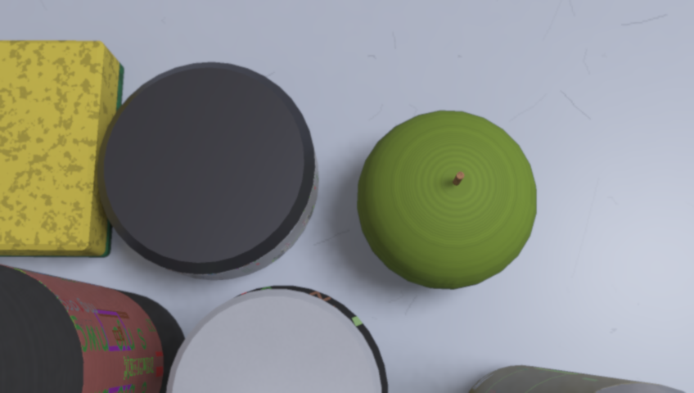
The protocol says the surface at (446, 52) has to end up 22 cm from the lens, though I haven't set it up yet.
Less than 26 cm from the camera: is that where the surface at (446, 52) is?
No.

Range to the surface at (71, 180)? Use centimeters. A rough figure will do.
28 cm.

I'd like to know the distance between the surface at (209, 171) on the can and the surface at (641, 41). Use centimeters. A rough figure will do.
20 cm.

